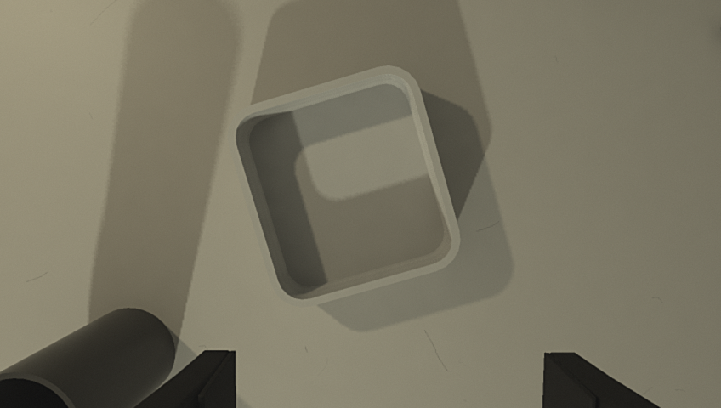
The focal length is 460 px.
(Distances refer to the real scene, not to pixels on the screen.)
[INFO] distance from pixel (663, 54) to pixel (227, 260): 33 cm
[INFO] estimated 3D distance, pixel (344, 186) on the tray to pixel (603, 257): 19 cm
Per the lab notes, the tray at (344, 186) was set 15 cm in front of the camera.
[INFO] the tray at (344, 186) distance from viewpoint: 15 cm
